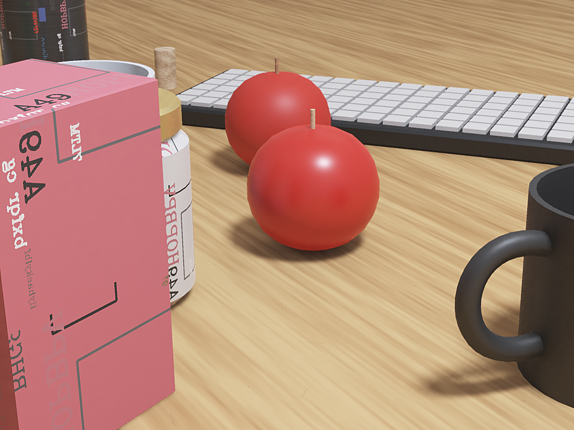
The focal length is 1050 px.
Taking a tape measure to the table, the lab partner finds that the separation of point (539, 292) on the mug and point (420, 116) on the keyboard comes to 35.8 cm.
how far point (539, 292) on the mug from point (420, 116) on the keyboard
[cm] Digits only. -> 35.8
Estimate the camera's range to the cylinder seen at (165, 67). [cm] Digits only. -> 91.2
